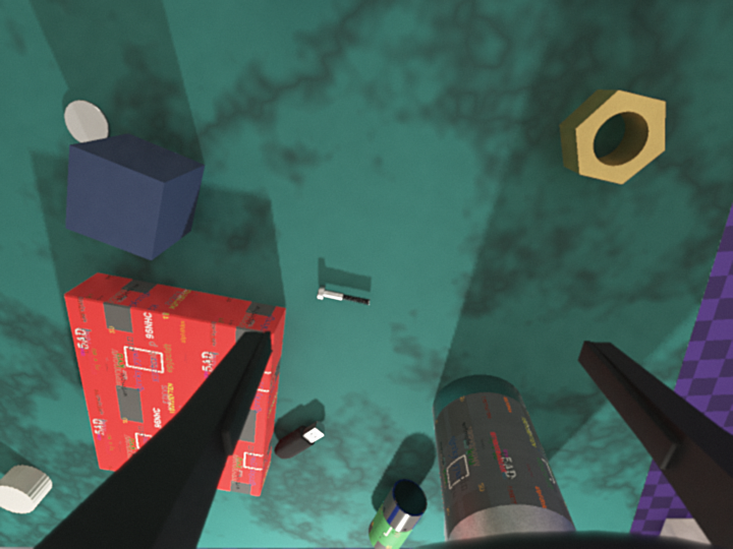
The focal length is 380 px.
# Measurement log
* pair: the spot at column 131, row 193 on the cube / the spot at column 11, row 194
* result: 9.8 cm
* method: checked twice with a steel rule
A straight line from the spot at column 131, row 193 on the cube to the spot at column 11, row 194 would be 9.8 cm long.
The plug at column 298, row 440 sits 25 cm from the camera.
